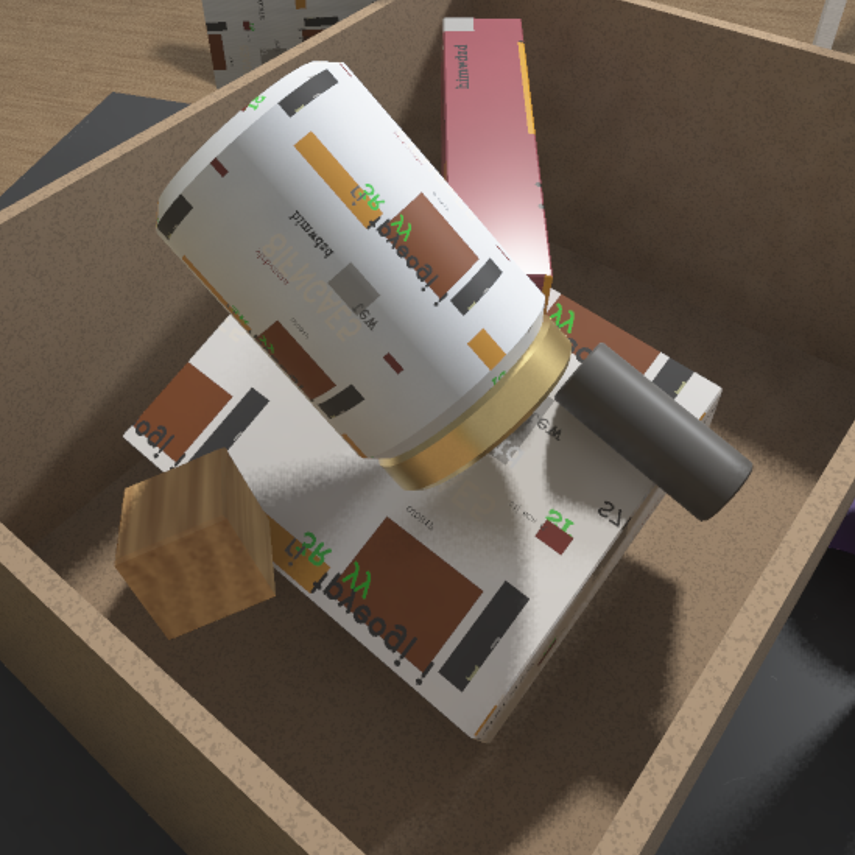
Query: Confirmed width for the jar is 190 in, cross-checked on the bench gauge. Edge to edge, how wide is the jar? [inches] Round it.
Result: That 190 in doesn't fit this picture. I'd estimate 3 in.
